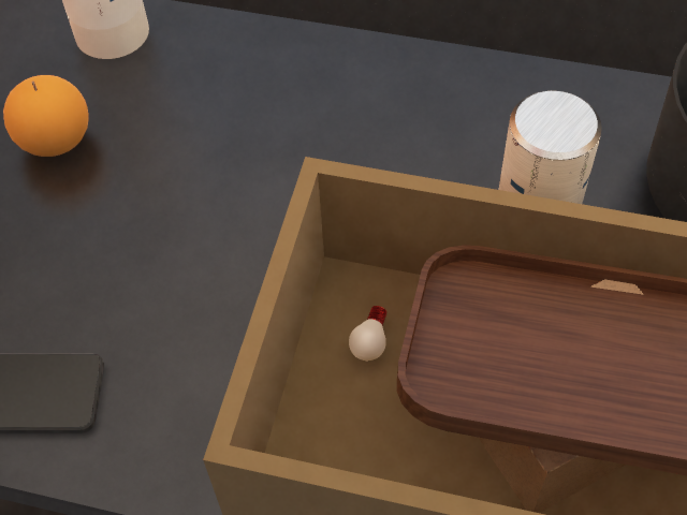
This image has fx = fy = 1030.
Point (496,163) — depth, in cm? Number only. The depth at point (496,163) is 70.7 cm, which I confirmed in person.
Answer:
70.7
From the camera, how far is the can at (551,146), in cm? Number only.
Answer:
60.9
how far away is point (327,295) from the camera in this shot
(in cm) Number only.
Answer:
64.9
